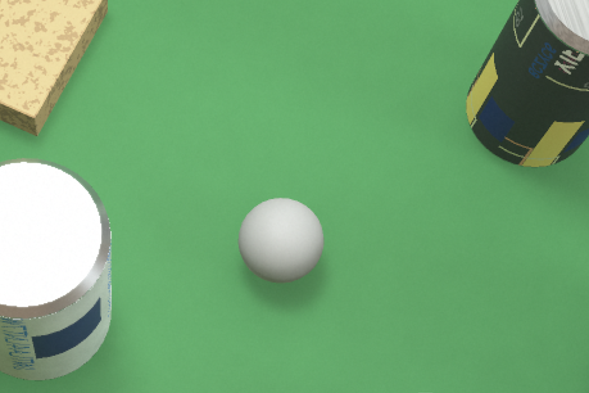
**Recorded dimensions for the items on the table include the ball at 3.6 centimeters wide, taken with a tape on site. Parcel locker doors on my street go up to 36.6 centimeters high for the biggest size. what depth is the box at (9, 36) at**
The camera is 57.9 centimeters from the box at (9, 36).

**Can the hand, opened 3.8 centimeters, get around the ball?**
yes

